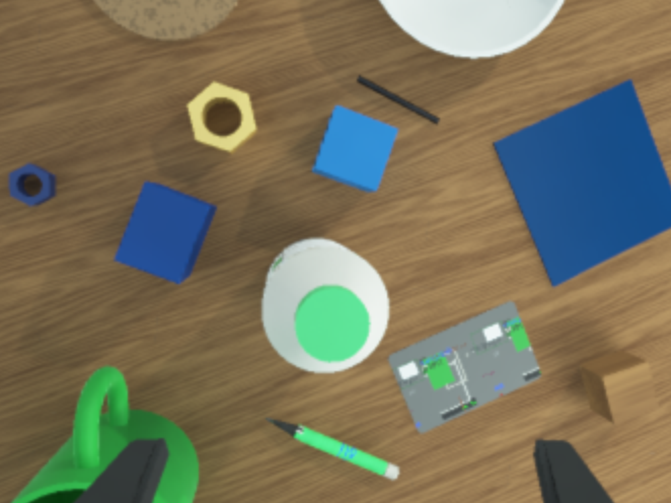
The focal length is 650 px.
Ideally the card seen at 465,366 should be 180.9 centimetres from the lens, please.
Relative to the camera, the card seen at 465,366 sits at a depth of 39.4 centimetres.
